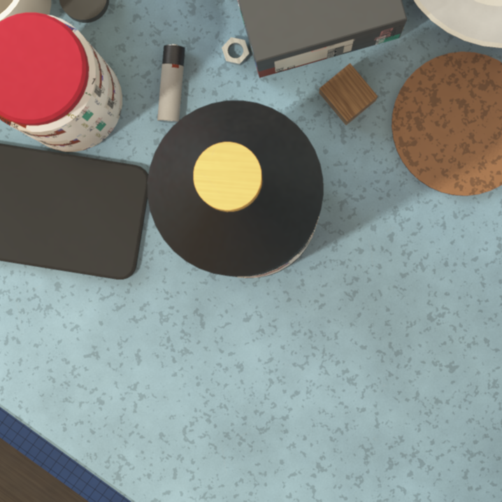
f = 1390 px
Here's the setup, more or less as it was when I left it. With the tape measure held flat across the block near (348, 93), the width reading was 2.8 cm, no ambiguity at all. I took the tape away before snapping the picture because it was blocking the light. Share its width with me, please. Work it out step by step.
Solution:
Physical span ≈ 2.8 cm (given)
So the width is 2.8 cm.
